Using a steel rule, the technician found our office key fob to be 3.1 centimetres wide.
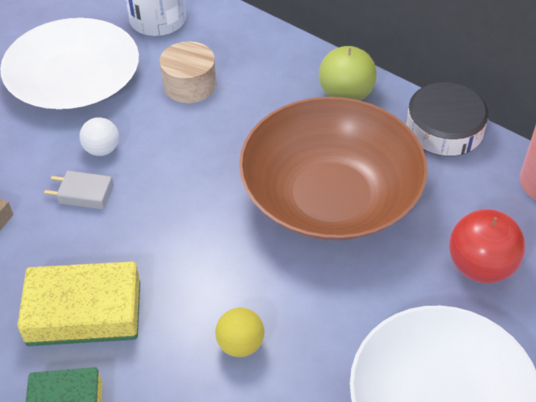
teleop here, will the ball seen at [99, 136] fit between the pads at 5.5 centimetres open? Yep
